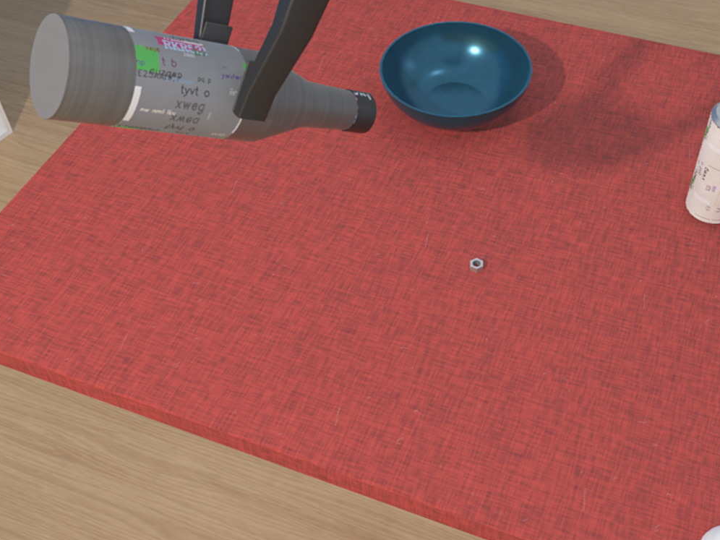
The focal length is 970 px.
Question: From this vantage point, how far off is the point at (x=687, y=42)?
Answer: About 271.7 cm.

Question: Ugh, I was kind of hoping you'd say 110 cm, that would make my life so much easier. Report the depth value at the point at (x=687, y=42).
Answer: Looks like 271.7 cm.

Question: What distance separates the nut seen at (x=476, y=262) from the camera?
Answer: Around 100.8 cm.

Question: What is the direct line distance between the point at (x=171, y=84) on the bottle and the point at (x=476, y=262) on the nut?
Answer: Roughly 50 cm in a straight line.

